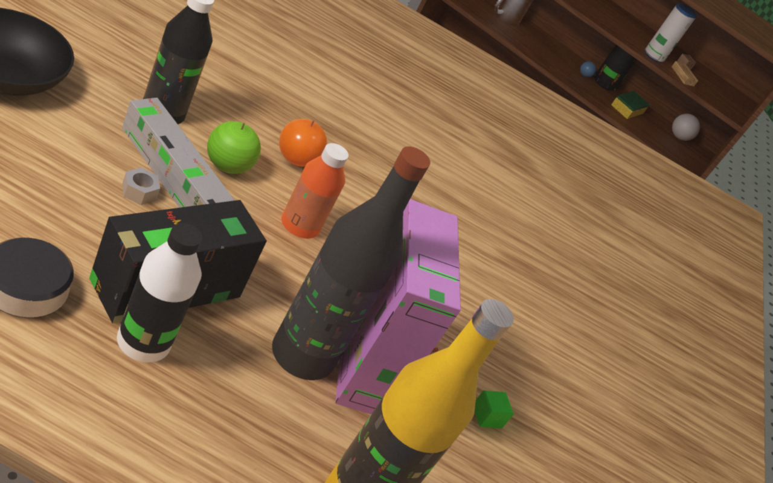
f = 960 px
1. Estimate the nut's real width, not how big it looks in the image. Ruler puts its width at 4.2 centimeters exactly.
4.2 centimeters
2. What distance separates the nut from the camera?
~112.1 centimeters
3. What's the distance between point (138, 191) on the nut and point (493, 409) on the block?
~48.2 centimeters
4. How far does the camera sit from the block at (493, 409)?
~109.2 centimeters
